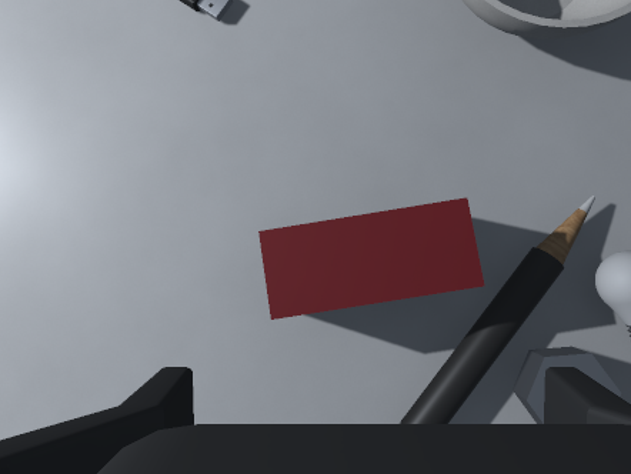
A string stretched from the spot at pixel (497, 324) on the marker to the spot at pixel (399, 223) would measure 6.4 cm.
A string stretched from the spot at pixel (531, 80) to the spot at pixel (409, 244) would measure 10.9 cm.
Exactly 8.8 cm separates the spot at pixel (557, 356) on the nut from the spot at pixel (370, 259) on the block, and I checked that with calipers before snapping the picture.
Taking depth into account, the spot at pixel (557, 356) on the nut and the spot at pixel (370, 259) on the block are 8.8 cm apart.
